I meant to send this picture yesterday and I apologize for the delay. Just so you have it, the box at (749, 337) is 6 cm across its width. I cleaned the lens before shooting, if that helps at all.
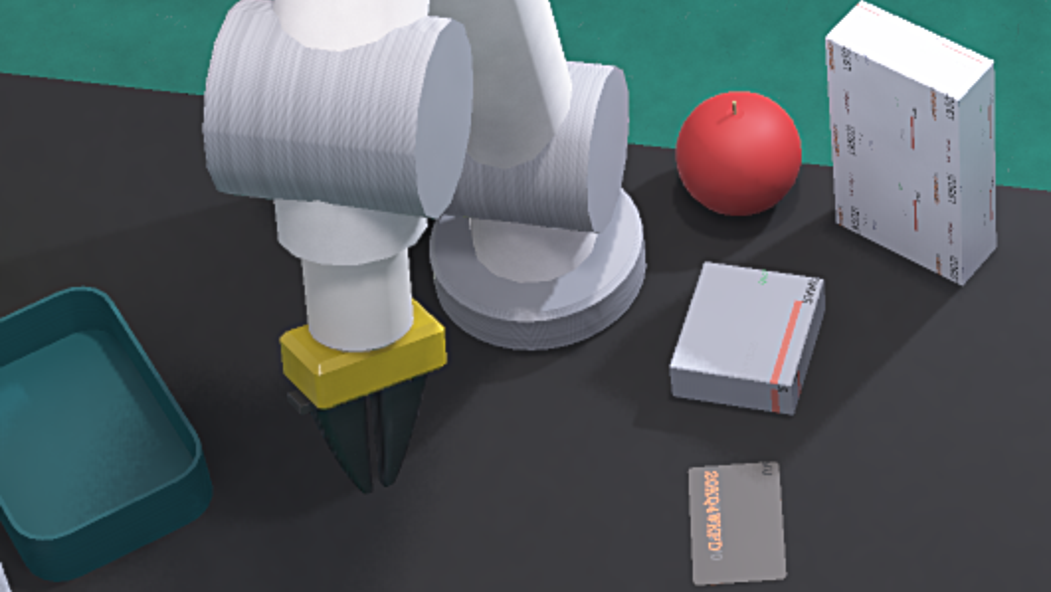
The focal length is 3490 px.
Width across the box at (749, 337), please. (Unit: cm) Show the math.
Physical size ≈ 6.0 cm (your figure)
No estimate is needed, so the answer is 6.0 cm.
